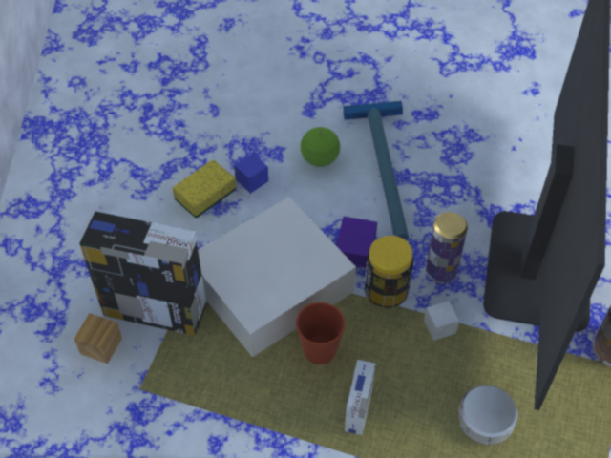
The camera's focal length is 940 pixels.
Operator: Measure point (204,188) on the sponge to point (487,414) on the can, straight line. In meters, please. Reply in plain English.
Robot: The straight-line distance between point (204,188) on the sponge and point (487,414) on the can is 0.62 m.
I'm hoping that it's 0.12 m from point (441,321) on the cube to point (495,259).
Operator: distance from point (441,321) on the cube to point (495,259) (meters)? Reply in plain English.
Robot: As the crow flies, point (441,321) on the cube to point (495,259) is 0.18 m.
